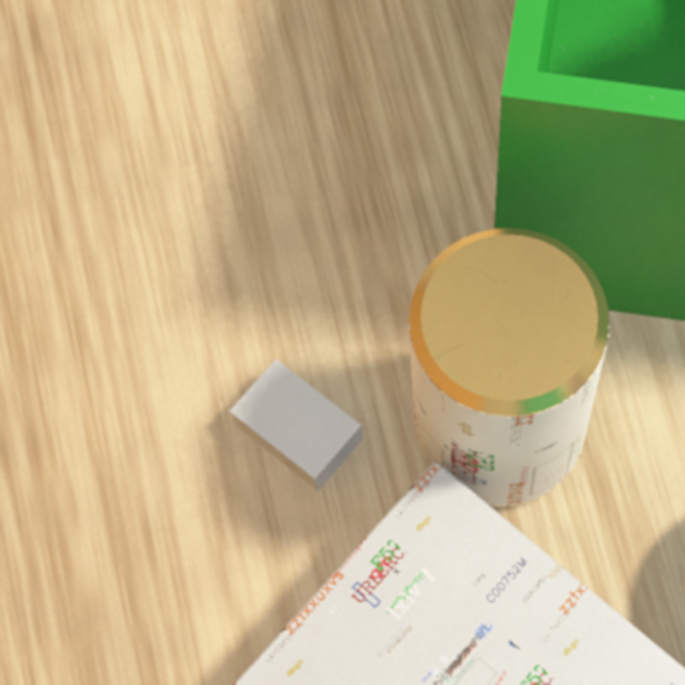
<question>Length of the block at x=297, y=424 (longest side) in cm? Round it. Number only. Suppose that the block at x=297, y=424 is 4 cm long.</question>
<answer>4</answer>
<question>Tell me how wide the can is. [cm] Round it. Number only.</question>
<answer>6</answer>
